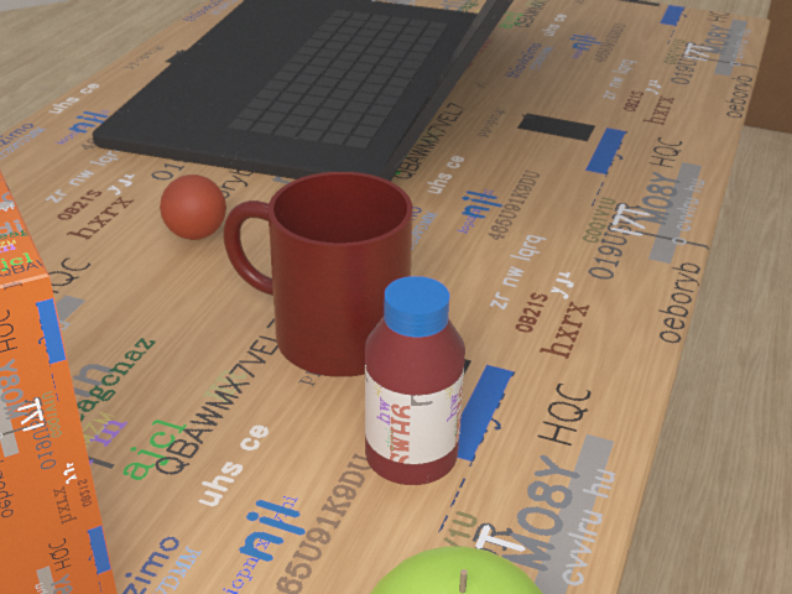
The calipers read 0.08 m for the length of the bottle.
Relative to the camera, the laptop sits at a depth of 0.654 m.
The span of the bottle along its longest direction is 0.08 m.
